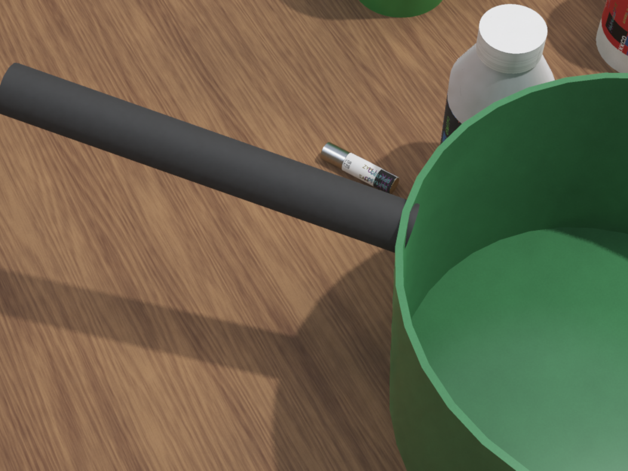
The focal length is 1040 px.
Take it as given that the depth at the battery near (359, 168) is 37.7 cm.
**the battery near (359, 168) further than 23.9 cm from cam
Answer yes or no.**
Yes.

